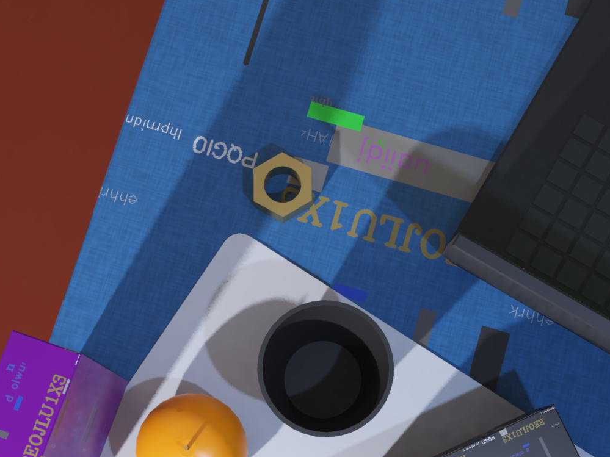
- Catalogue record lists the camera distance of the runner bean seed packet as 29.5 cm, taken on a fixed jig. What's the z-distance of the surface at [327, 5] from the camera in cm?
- I'd say 84.7 cm.
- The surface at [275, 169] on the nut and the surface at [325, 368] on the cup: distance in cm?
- Estimated: 13.7 cm.
